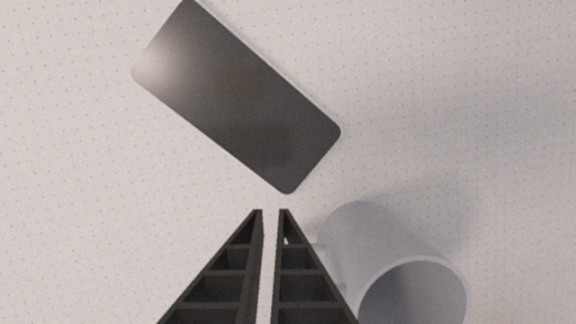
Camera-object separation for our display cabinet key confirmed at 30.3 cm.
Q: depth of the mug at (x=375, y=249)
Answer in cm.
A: 19.8
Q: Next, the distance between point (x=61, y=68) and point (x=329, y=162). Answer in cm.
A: 19.3
